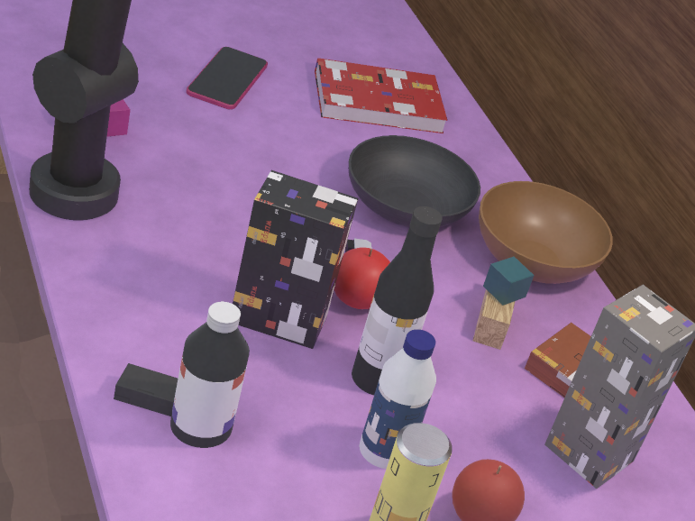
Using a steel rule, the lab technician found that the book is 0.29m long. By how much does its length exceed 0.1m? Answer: 0.19m
